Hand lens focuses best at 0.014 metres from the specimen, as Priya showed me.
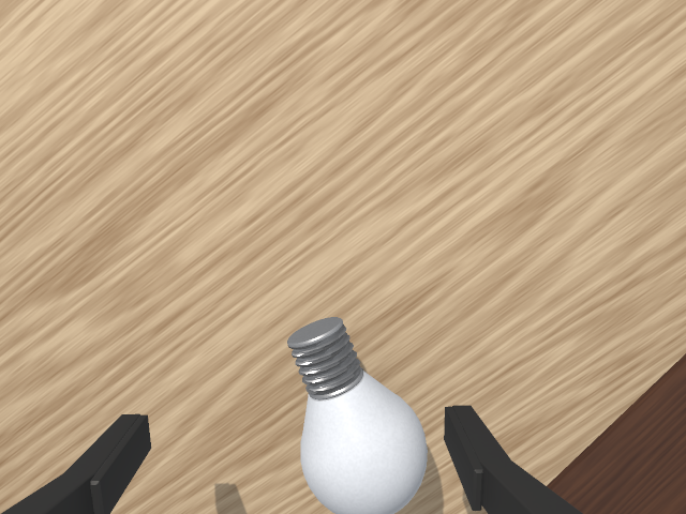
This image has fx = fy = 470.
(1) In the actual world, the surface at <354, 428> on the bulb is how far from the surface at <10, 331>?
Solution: 0.113 metres
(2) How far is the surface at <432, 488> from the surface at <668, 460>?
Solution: 0.077 metres
